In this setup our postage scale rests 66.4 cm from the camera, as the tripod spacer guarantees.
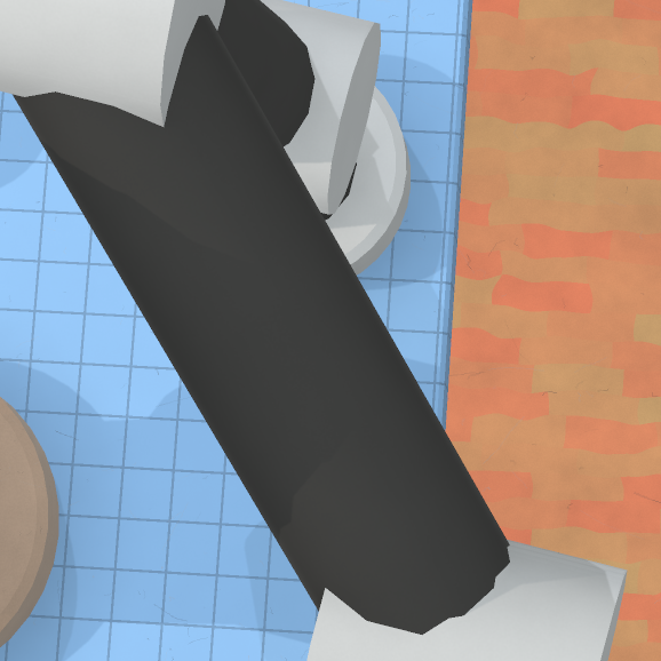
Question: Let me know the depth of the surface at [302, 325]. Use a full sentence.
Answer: The surface at [302, 325] is at a depth of 98.9 cm.

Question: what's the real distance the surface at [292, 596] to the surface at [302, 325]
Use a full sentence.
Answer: The surface at [292, 596] and the surface at [302, 325] are 50.1 cm apart.

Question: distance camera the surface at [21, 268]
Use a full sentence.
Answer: The camera depth at the surface at [21, 268] is 150.9 cm.

